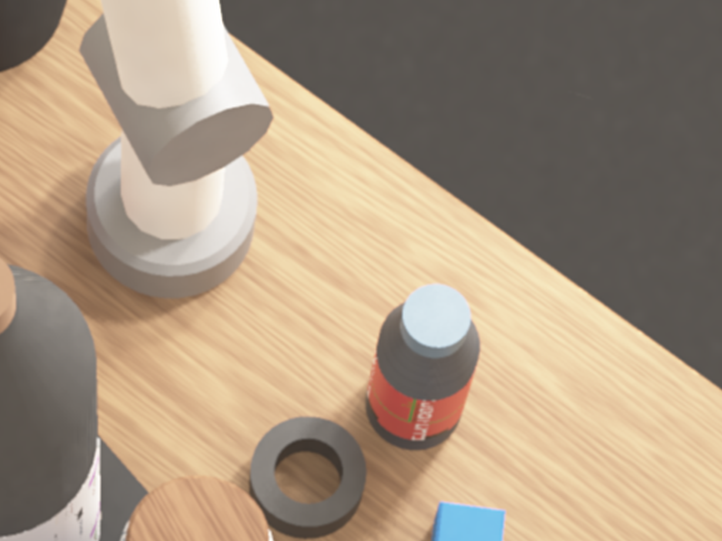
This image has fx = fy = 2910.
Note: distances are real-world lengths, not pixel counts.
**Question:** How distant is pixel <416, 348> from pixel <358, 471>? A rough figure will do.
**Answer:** 9 cm.

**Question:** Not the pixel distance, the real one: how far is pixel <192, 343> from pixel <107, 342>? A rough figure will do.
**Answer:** 4 cm.

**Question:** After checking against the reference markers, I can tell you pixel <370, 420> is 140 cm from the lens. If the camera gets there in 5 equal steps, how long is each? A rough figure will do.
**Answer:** 28 cm.

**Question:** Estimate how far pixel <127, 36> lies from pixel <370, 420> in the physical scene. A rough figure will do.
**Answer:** 28 cm.

